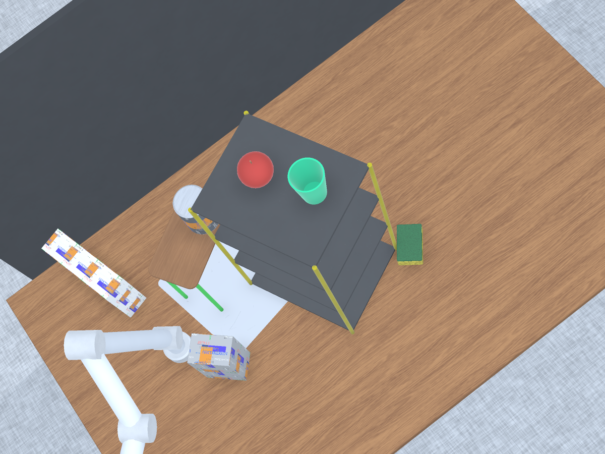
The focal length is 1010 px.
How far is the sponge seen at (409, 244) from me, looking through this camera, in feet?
~7.5 feet
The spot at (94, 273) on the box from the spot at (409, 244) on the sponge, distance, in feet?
~2.3 feet
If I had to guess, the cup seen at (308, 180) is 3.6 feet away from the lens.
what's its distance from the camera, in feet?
~6.1 feet
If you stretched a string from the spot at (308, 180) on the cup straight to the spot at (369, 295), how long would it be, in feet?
~1.7 feet
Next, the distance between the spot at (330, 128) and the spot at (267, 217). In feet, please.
~2.1 feet
